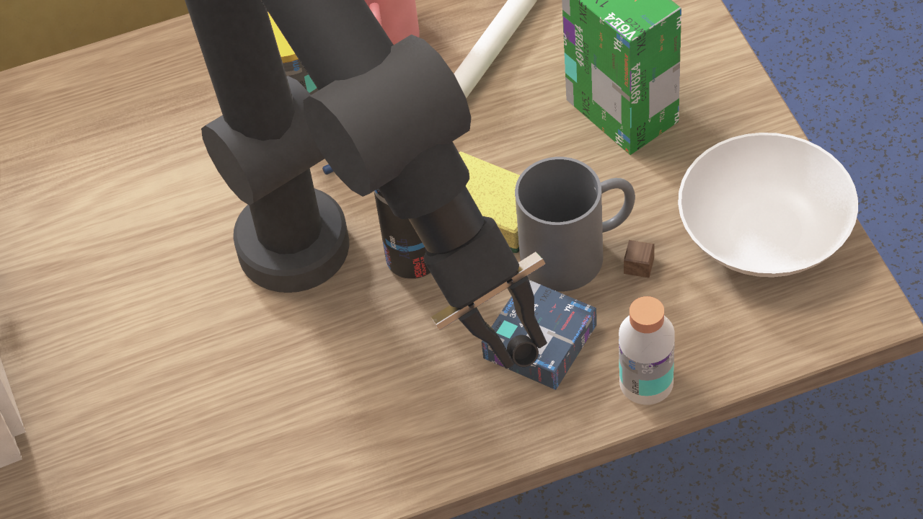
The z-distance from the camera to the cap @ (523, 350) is 5 ft.
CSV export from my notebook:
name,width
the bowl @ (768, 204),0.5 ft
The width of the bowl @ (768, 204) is 0.5 ft.
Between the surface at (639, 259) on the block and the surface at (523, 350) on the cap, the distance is 1.1 ft.
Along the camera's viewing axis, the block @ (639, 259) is 5.6 ft out.
